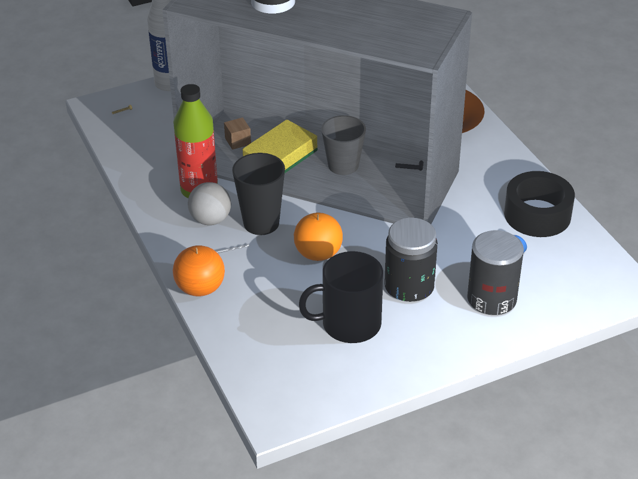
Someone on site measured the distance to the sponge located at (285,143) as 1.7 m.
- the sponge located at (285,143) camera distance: 1.7 m
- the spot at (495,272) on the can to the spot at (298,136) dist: 0.4 m
